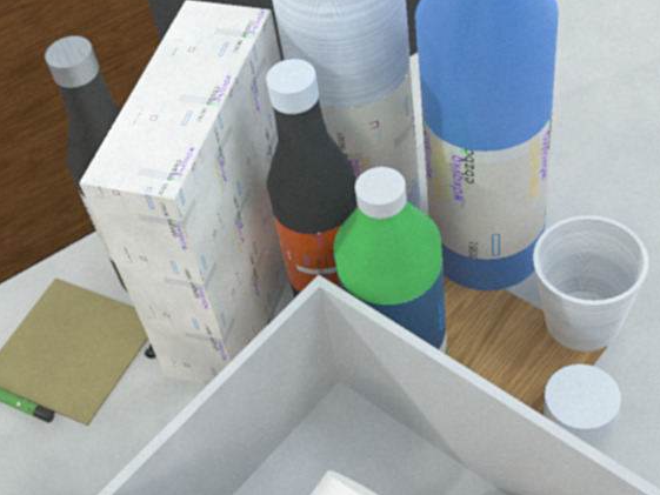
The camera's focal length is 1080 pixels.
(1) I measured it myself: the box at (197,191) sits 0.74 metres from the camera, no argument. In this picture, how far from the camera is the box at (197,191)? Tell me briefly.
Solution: From what you told me, 0.74 metres.
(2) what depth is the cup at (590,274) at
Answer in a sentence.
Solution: That's 0.903 metres.
